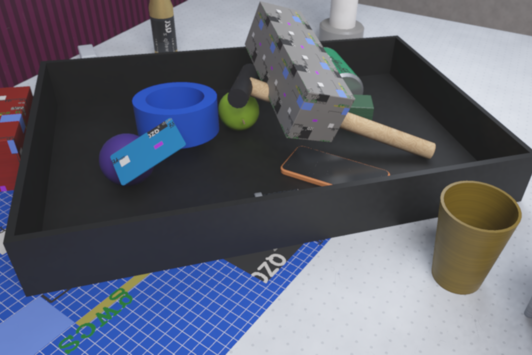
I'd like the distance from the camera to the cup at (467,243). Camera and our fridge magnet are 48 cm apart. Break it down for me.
Actual size ≈ 6.9 cm
Edge pixels: (438, 218), (499, 255)
Apparent size = sqrt((499 - 438)^2 + (255 - 218)^2) = 71 px
Focal length ≈ 500 px
Distance from the camera = focal length * actual size / apparent size = 500 * 6.9 / 71 = 48.6 cm
